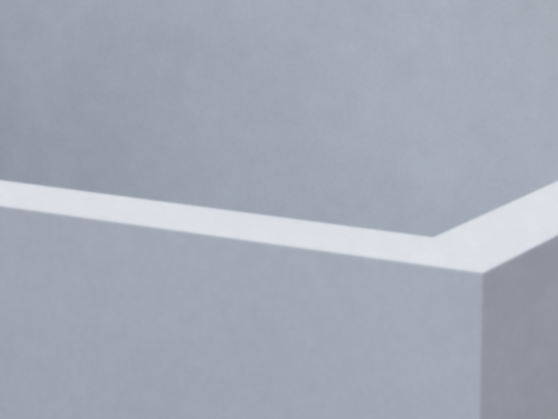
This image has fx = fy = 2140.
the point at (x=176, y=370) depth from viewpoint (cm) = 19.3
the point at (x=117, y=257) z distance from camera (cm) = 19.4
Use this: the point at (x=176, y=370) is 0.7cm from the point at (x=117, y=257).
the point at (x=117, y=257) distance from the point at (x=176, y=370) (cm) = 0.7
